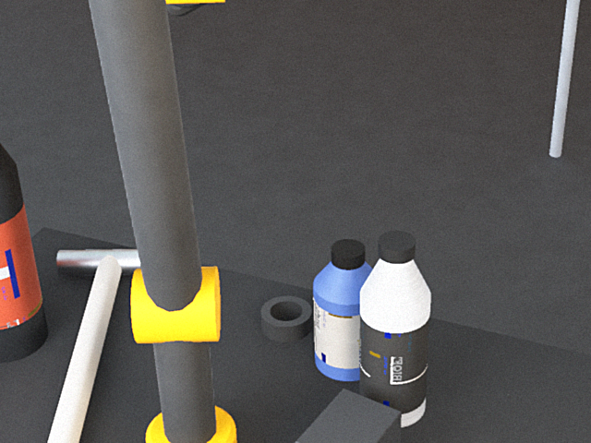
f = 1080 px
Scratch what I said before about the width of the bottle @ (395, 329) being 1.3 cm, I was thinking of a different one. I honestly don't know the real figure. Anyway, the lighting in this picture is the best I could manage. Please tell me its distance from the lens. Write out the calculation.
True size ≈ 5.6 cm
Edges: (361, 328), (429, 329)
Size in the image = √((429 − 361)² + (329 − 328)²) = 68 px
Depth = focal length × true size / size in the image = 1080 × 5.6 / 68 = 88.9 cm
